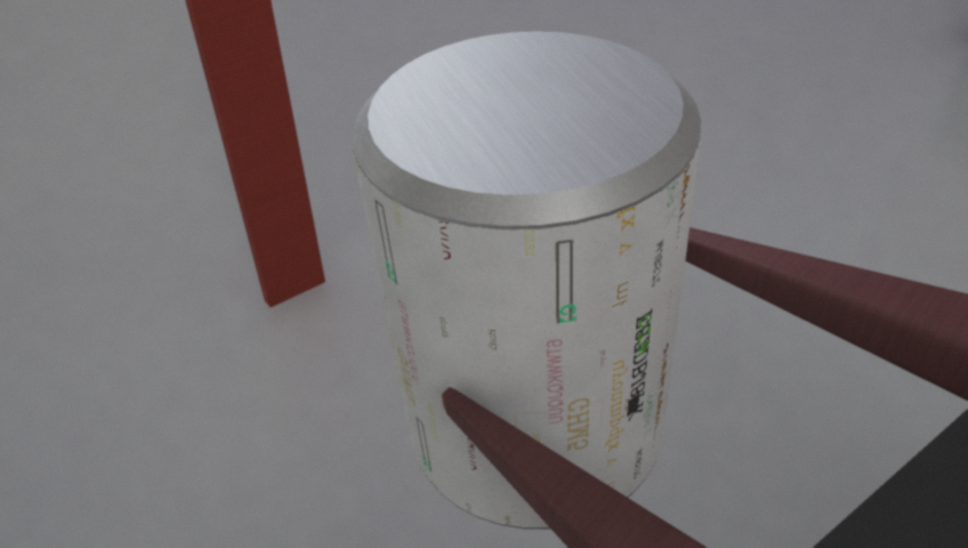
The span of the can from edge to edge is 0.069 metres.
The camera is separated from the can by 0.153 metres.
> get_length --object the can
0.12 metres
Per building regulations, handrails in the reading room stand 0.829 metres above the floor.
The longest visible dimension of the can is 0.12 metres.
